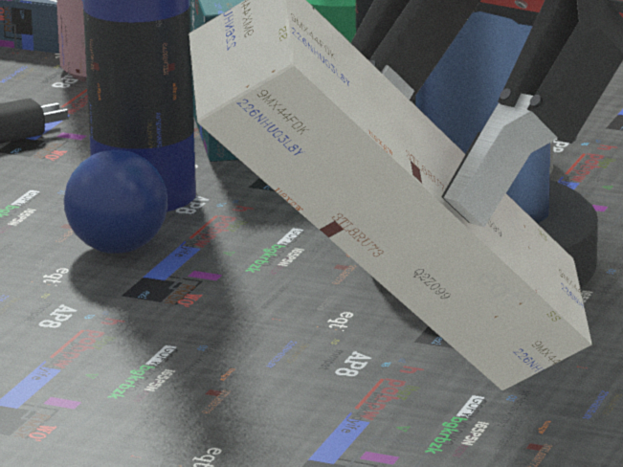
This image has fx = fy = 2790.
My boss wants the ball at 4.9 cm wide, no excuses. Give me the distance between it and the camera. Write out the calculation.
Physical span ≈ 5.5 cm
Opposite edges: (64, 201), (166, 201)
Span in the image = 166 - 64 = 102 px
Distance from the camera = focal length × physical span / span in the image = 2790 × 5.5 / 102 = 150.4 cm
